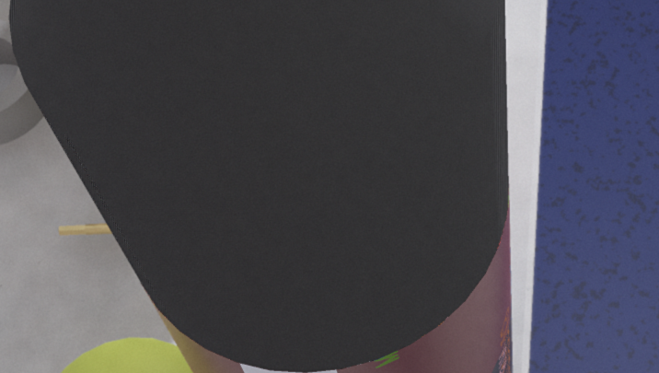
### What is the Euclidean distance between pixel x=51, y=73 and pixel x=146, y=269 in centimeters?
Somewhere around 5.5 centimetres.

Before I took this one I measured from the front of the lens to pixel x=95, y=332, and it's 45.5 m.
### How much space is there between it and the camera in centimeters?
That 45.5 m doesn't fit this picture. I'd estimate 45.5 centimetres.

